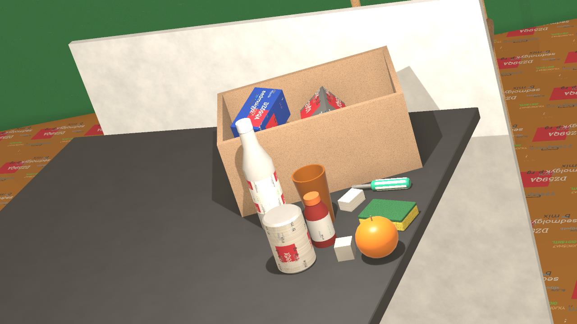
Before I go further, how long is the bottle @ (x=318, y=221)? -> 0.11 m
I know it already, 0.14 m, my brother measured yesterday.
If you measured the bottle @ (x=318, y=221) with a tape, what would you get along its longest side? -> 0.14 m
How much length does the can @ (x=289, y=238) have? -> 0.16 m
